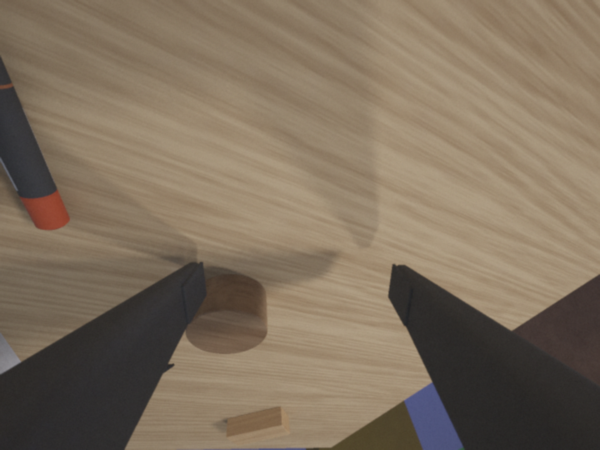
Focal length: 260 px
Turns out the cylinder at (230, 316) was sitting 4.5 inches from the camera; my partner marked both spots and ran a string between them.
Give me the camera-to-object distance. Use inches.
4.5
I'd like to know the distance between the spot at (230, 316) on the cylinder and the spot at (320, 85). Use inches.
3.8
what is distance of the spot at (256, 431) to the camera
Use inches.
8.9
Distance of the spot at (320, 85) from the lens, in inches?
3.3
